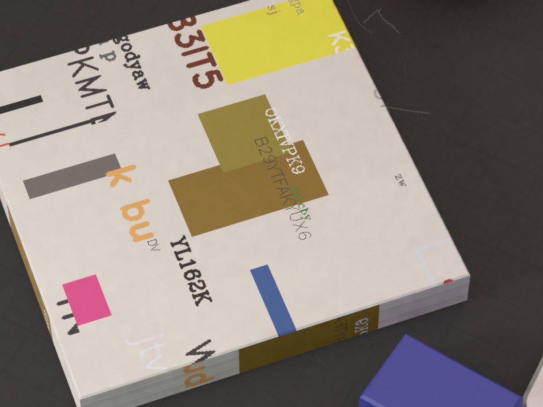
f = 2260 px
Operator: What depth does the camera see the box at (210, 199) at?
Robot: Roughly 92.9 cm
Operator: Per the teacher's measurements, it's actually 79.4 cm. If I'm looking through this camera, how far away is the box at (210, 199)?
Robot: 79.4 cm
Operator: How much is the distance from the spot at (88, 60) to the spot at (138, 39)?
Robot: Roughly 2.1 cm
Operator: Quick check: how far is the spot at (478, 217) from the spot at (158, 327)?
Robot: Roughly 12.7 cm
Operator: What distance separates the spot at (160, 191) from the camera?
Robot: Roughly 79.6 cm
